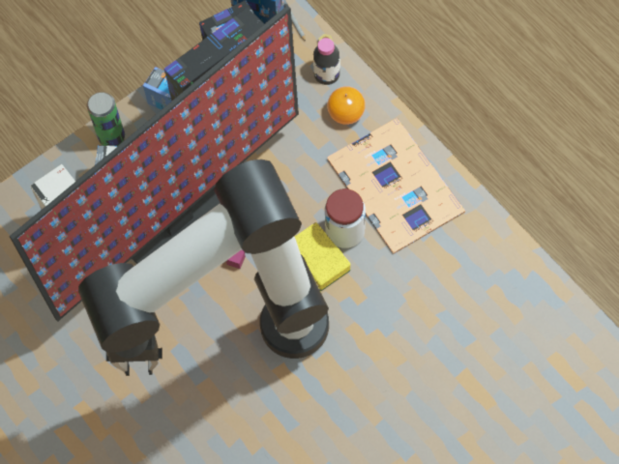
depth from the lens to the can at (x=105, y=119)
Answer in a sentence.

That's 2.63 meters.

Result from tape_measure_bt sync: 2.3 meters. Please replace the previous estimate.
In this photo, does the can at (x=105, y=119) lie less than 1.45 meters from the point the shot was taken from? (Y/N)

N

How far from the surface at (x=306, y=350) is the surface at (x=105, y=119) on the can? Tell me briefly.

Straight line: 0.5 meters.

